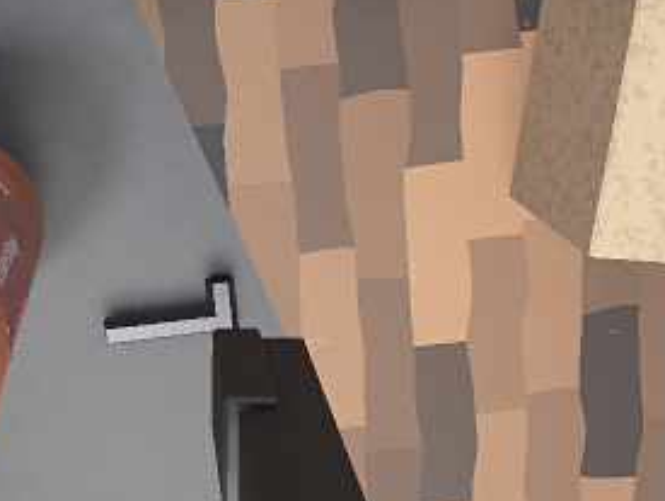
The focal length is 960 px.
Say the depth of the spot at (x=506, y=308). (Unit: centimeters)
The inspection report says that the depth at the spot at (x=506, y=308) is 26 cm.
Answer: 26 cm
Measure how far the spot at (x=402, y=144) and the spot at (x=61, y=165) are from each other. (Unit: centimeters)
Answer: around 8.4 cm
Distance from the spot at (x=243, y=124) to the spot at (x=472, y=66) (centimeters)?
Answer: around 5.7 cm
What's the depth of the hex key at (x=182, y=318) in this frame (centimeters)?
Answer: around 23.8 cm
